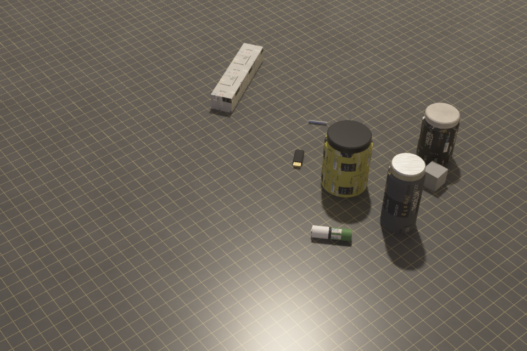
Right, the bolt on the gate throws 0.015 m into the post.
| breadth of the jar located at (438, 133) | 0.07 m. |
